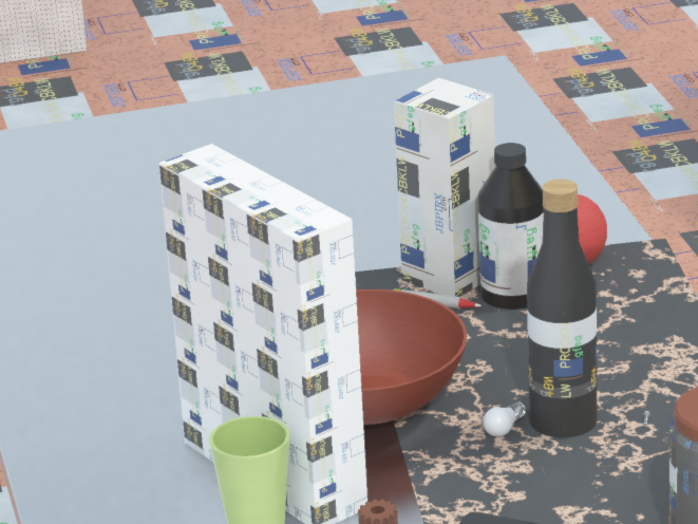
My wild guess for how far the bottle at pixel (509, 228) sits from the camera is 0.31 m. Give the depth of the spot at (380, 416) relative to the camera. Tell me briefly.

Around 2.41 m.

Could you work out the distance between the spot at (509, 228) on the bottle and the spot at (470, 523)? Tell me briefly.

approx 0.39 m

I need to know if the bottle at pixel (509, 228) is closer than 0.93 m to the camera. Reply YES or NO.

NO.

